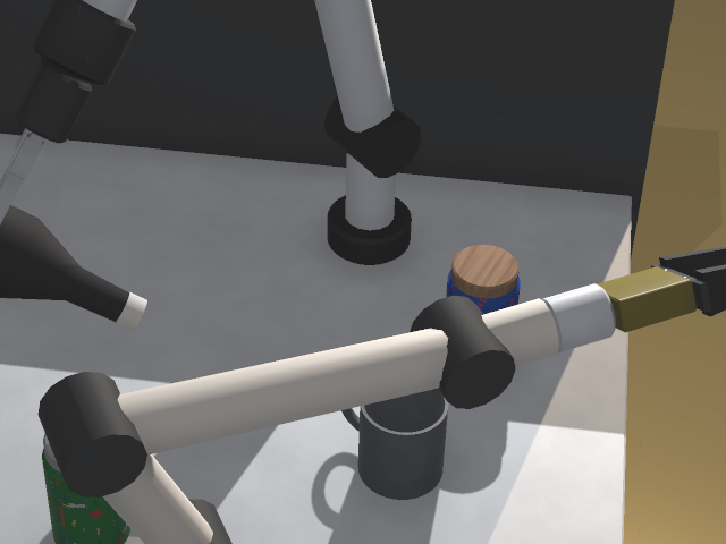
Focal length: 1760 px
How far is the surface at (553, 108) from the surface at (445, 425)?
44 centimetres
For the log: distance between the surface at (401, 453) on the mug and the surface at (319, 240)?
36 centimetres
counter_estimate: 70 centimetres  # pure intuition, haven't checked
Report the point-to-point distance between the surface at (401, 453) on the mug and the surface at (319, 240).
36 centimetres
